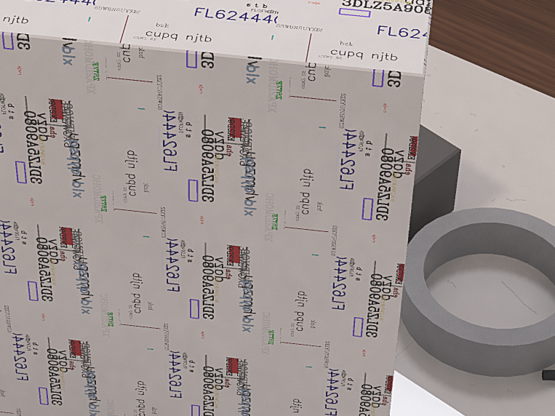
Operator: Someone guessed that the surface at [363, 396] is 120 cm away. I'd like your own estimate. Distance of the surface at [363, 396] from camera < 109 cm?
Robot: Yes.
